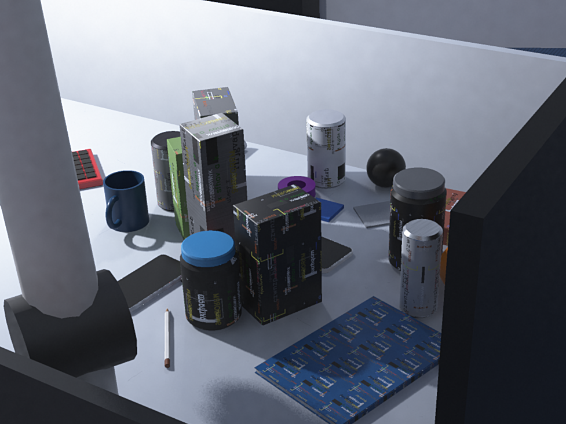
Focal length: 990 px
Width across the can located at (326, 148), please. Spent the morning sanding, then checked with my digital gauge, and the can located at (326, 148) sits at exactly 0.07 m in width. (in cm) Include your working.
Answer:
Real span = 7.0 cm (your figure)
Answer: 7.0 cm
